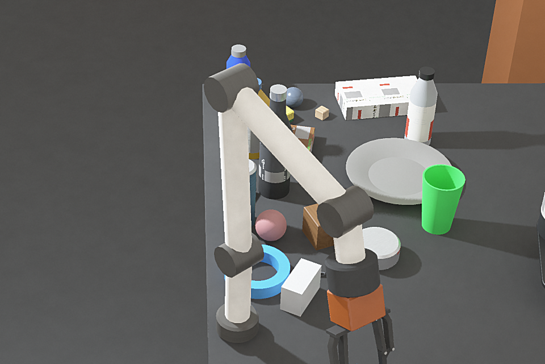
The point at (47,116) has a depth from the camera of 3.61m.
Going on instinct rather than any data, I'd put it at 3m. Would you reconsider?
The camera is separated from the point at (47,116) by 3.61m.
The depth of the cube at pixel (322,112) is 2.41m.
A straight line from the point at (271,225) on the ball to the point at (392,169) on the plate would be 0.33m long.
